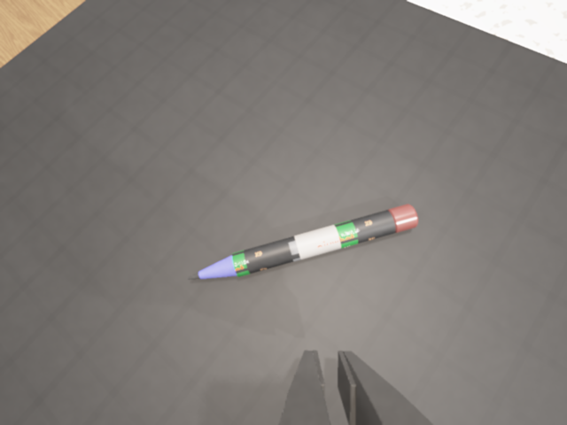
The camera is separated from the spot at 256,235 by 20 centimeters.
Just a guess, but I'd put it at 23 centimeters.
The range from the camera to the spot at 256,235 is 20 centimeters.
